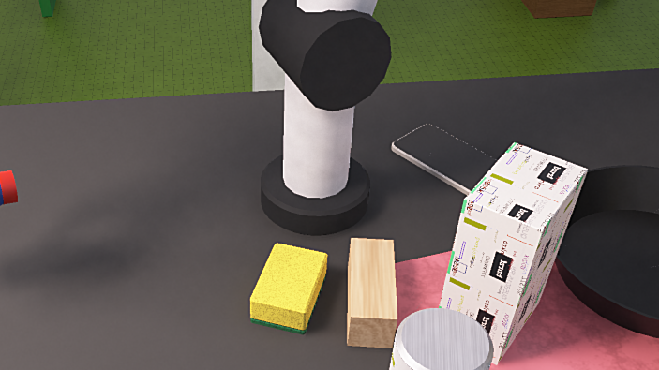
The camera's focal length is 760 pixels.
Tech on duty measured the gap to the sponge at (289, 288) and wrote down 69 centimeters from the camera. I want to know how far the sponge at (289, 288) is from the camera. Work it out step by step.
Depth ~ 69.0 cm, as given
There's nothing to calculate: the depth is 69.0 cm.
